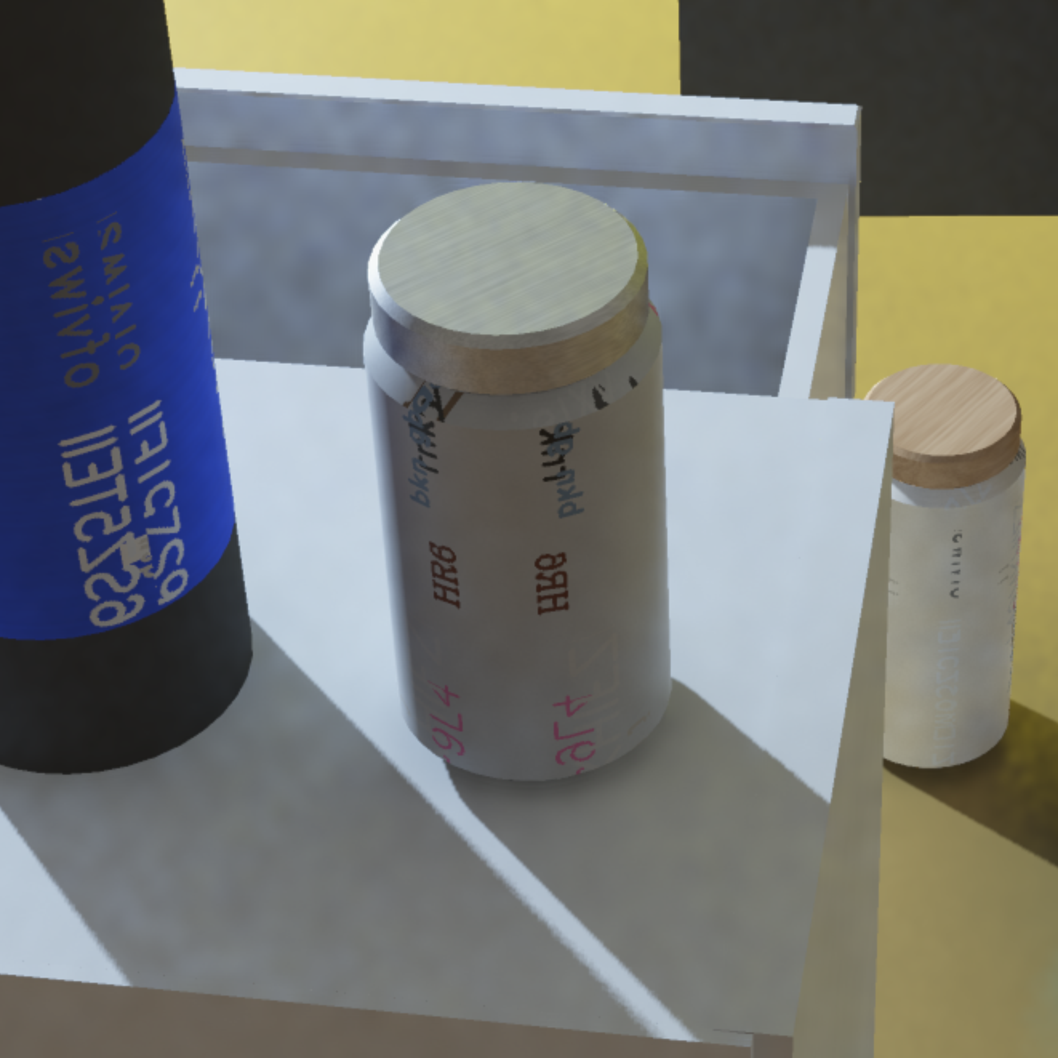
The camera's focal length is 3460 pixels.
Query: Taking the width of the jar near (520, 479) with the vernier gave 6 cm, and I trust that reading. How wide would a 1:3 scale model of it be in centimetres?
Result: 2 centimetres
